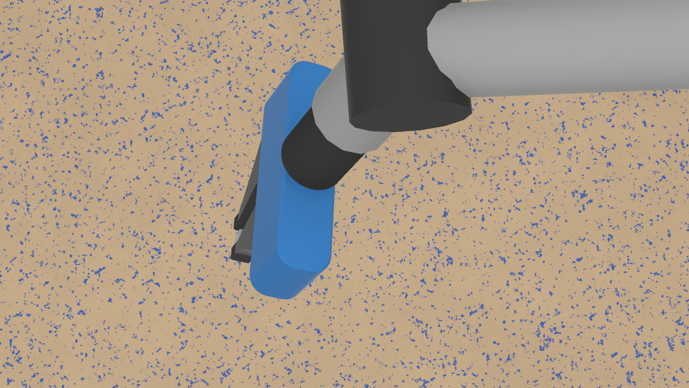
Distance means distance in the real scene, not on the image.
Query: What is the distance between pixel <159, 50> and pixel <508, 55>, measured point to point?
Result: 47.7 centimetres.
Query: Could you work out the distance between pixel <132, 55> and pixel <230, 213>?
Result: 15.6 centimetres.
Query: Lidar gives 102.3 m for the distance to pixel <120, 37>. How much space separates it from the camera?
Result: That 102.3 m doesn't fit this picture. I'd estimate 102.3 centimetres.
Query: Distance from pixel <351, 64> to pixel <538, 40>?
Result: 9.8 centimetres.
